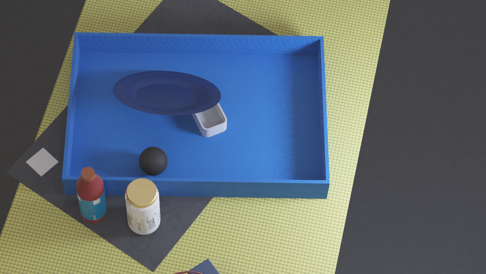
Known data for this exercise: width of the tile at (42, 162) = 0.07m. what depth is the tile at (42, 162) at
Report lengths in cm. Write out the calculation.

Actual size = 7.0 cm (given)
Endpoints: (34, 169), (50, 154)
Size in pixels = √((50 - 34)² + (169 - 154)²) = 22 px
Focal length ≈ 1220 px
Distance = focal length × actual size / size in pixels = 1220 × 7.0 / 22 = 388.2 cm
